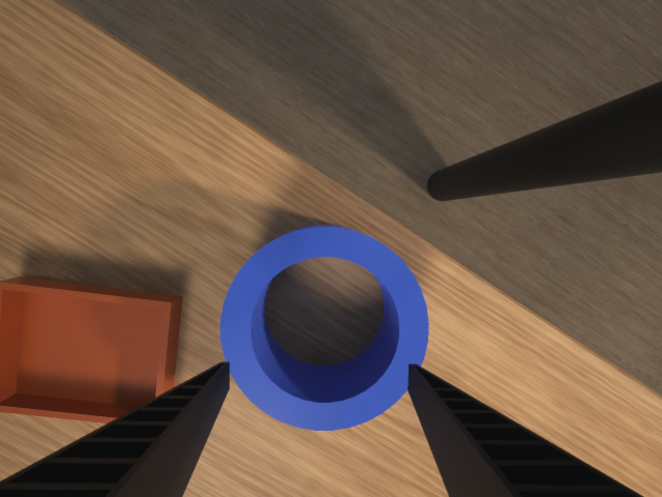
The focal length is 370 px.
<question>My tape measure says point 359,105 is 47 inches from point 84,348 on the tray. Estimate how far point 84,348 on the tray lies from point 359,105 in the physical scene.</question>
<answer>47 inches</answer>
